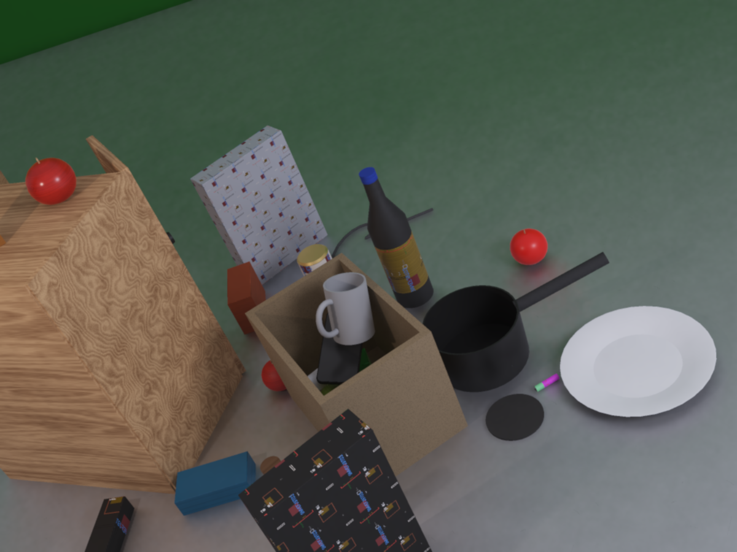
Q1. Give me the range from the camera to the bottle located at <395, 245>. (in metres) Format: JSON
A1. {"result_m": 1.68}

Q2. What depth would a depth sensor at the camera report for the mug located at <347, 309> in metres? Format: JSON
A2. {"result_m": 1.48}

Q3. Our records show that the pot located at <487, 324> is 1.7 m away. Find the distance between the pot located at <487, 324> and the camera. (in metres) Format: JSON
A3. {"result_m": 1.7}

